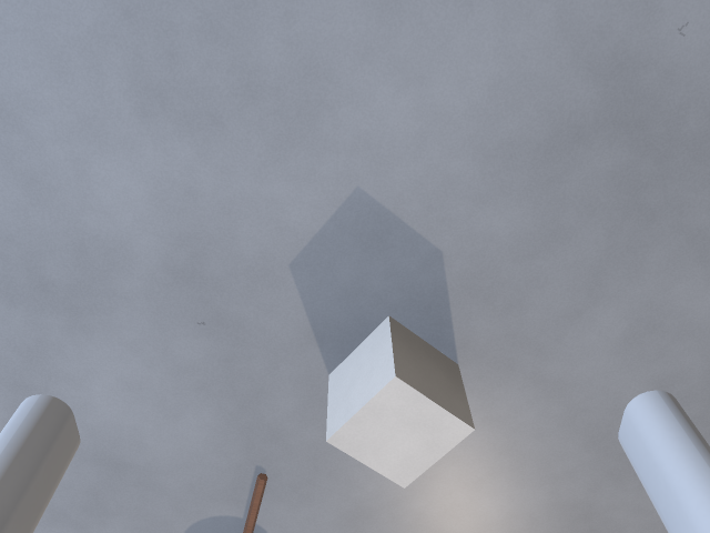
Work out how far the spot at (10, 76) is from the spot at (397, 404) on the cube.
~171 mm.
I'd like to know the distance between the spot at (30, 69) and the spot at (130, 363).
~120 mm.
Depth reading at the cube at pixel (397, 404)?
~219 mm.
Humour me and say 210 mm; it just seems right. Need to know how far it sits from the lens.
~219 mm.
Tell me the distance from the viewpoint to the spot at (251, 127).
~211 mm.
